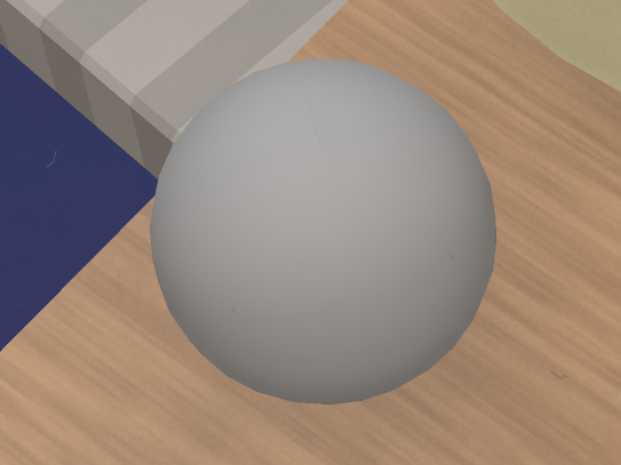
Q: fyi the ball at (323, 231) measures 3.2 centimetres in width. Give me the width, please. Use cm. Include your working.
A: Actual size = 3.2 cm (as stated)
No estimate is needed, so the answer is 3.2 cm.
